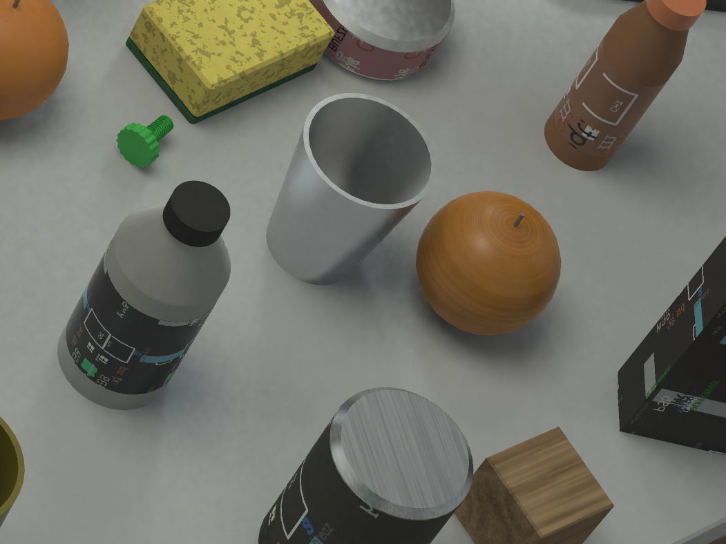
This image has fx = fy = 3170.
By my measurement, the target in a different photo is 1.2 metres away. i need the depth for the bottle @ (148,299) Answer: around 1.53 metres
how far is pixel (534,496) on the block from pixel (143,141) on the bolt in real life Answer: around 0.28 metres
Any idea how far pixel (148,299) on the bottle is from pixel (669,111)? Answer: around 0.46 metres
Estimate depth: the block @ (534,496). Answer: around 1.61 metres
